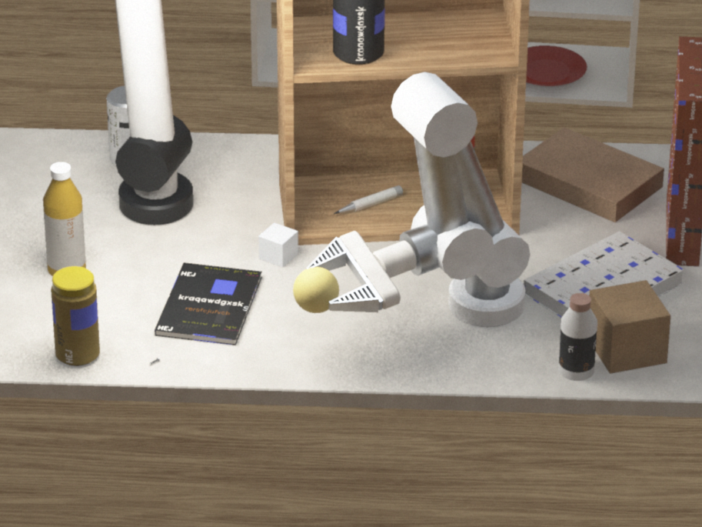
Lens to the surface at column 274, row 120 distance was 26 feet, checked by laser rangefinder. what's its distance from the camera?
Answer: 26 feet
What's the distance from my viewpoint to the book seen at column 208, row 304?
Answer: roughly 17.9 feet
